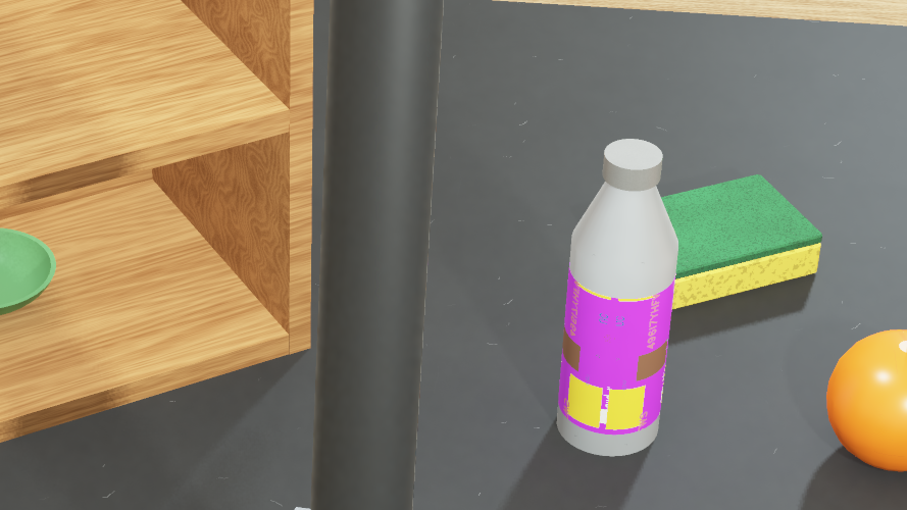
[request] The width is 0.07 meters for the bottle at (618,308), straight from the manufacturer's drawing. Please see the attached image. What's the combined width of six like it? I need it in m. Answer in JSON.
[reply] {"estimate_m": 0.42}
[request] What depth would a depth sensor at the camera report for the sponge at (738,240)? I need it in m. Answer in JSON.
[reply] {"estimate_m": 1.96}
